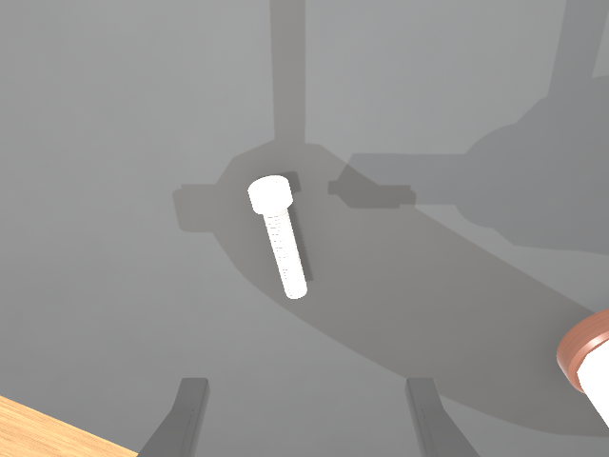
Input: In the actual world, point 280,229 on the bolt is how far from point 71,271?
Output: approximately 16.9cm
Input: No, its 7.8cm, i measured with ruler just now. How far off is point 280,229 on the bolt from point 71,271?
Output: 7.8cm
